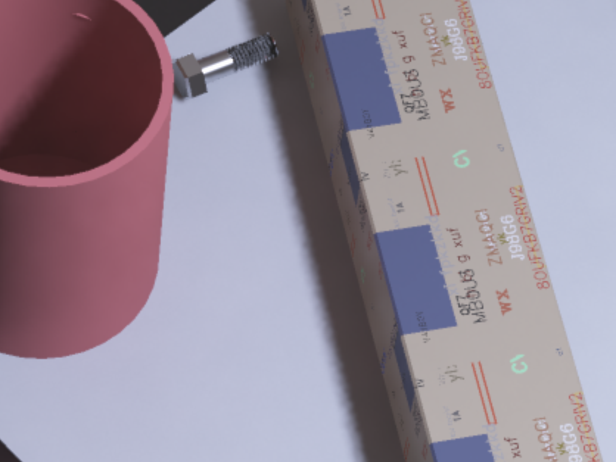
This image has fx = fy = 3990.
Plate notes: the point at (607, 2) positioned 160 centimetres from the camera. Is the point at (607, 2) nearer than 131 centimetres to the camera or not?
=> no
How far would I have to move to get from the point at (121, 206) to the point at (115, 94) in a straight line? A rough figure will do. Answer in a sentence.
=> It comes to 7 centimetres.
